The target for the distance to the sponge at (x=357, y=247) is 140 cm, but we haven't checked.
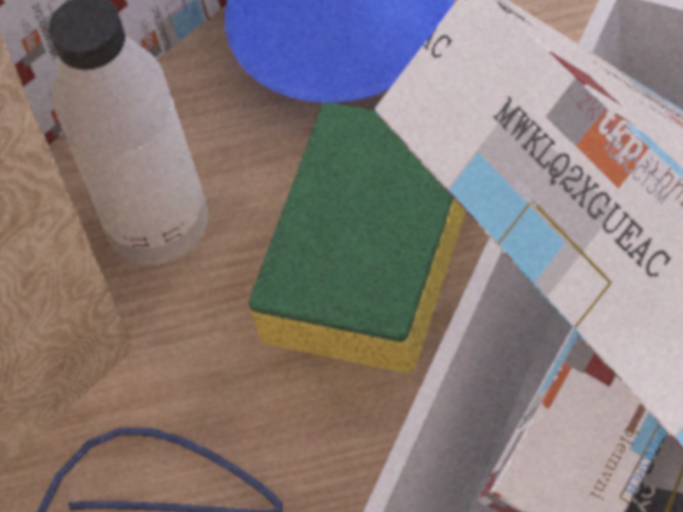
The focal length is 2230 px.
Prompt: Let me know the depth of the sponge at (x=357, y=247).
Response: Somewhere near 99 cm.

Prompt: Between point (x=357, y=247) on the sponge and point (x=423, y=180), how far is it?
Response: Roughly 4 cm in a straight line.

